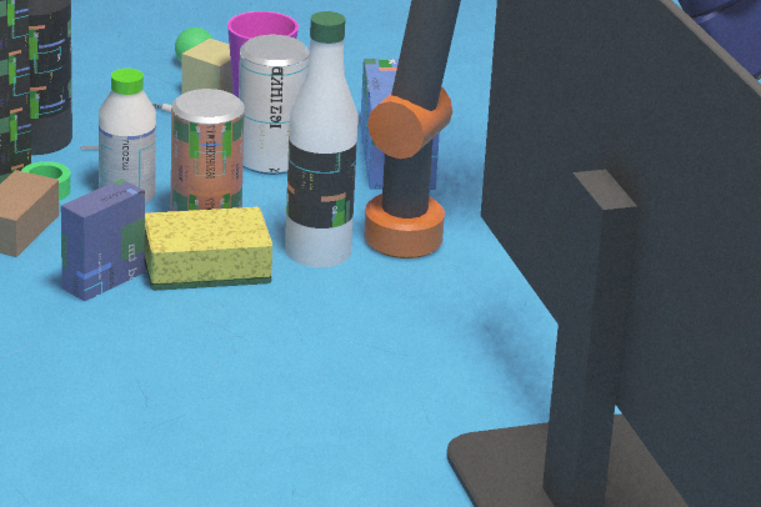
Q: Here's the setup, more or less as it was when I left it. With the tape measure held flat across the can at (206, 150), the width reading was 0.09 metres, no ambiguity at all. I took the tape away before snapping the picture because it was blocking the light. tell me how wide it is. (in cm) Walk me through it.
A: Real size = 9.0 cm (your figure)
Answer: 9.0 cm
